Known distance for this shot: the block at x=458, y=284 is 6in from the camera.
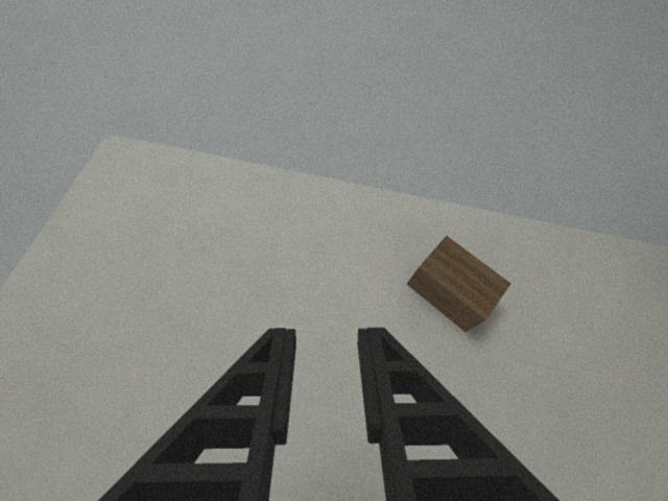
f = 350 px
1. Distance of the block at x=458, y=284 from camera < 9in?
yes
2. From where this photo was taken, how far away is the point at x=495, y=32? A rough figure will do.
11in
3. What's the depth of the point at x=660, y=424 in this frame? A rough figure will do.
6in
